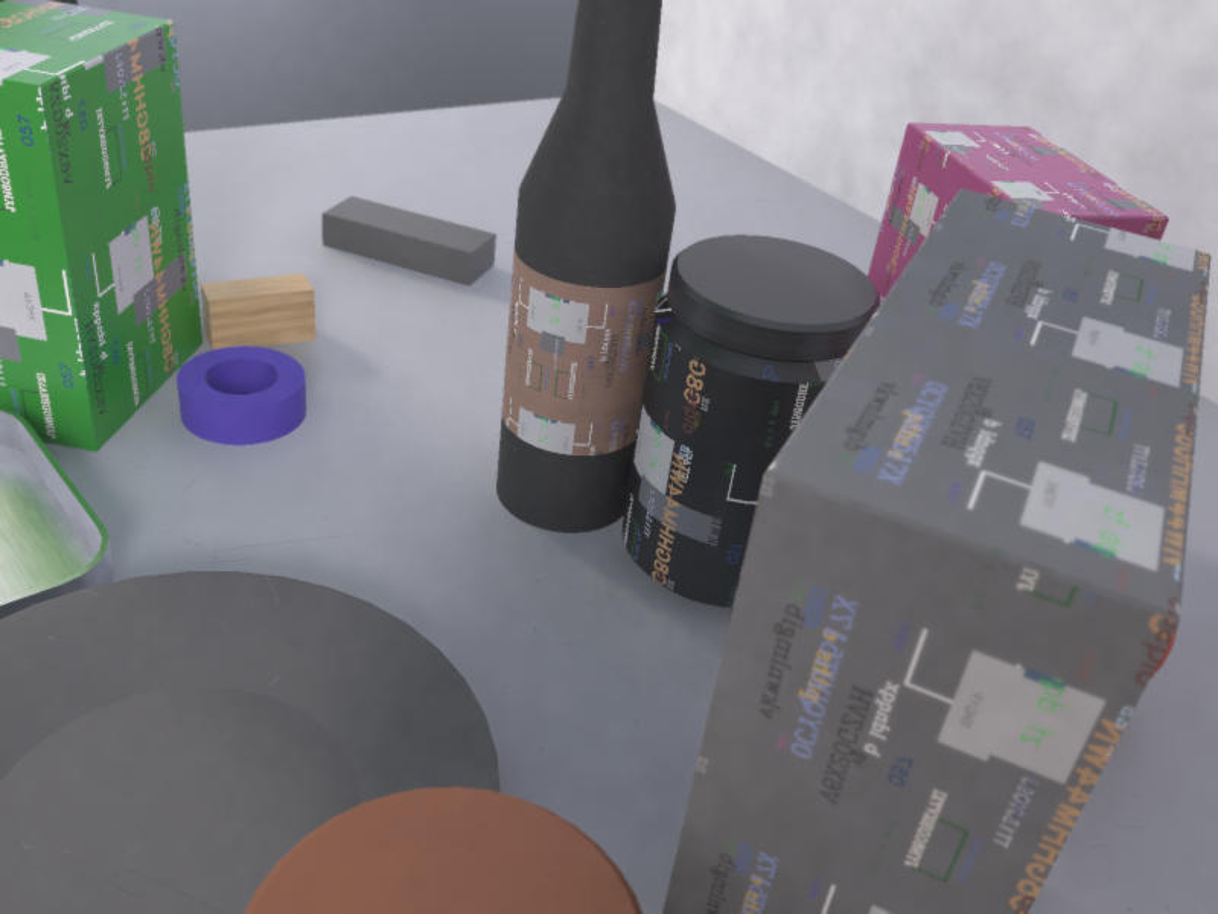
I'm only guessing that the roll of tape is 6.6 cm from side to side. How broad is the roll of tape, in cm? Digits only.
5.4
